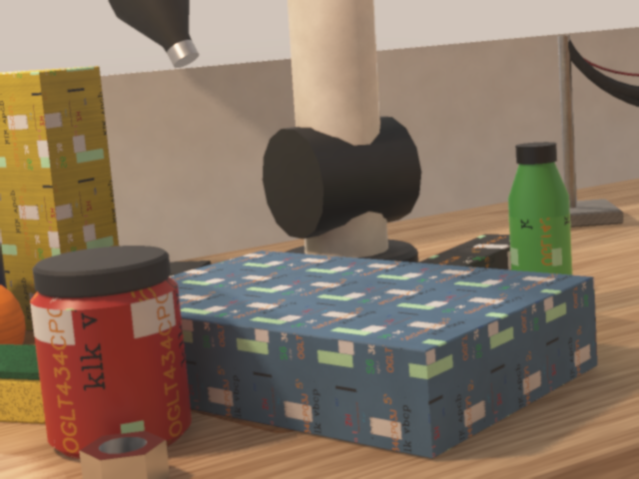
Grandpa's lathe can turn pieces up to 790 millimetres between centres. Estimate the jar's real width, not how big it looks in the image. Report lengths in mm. Looks like 80 millimetres.
